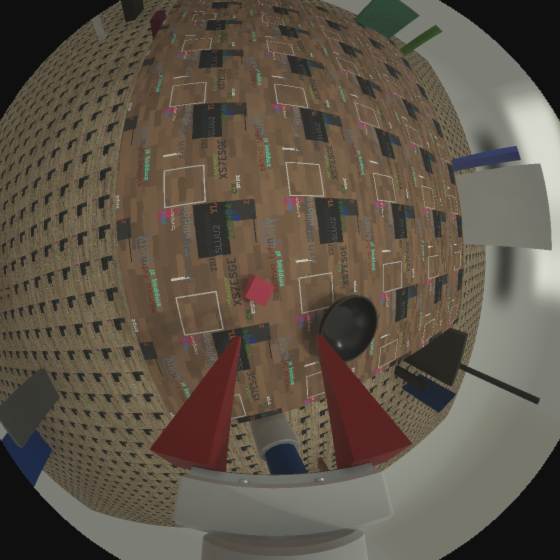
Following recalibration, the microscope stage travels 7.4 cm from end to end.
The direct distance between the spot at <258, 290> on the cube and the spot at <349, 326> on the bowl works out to 18 cm.
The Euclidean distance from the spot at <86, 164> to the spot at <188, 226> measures 138.9 cm.
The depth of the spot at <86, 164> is 69.1 cm.
